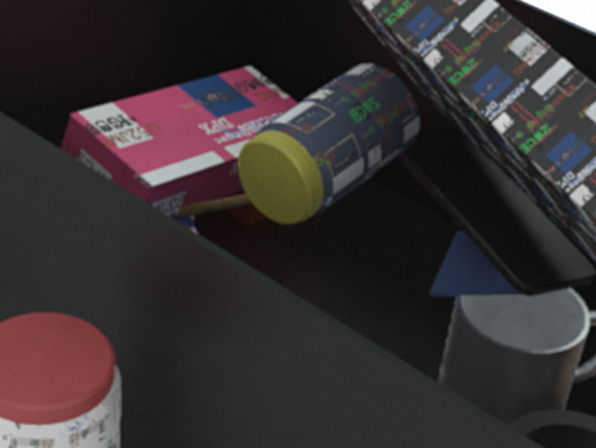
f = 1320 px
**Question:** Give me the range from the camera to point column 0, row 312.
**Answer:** It's 89.3 cm away.

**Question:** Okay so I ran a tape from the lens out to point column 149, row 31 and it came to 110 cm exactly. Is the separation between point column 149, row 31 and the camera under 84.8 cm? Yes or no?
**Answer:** no

